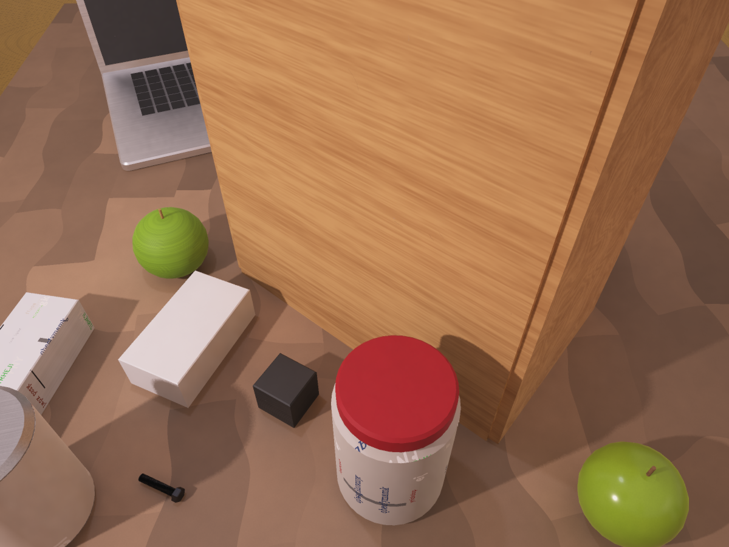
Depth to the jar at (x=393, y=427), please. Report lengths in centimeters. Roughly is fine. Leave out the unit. 31
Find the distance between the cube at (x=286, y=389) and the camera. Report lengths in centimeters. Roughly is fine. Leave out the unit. 43
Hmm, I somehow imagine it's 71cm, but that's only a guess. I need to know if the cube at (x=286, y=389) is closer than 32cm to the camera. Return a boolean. False
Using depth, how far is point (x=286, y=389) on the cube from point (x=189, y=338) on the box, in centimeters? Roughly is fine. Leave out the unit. 9
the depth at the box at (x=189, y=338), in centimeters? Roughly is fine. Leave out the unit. 46
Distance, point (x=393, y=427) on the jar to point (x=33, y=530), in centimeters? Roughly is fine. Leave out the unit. 24
